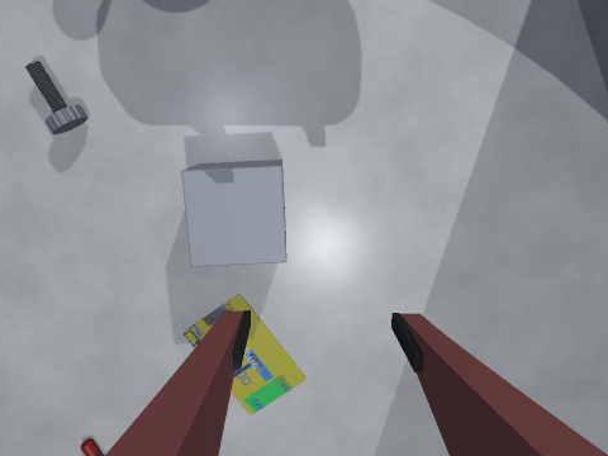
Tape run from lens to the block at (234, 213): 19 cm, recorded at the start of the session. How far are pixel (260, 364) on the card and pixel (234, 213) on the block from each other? about 10.7 cm
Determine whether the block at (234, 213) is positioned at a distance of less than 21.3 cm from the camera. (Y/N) Y
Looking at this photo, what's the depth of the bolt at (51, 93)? about 20.5 cm
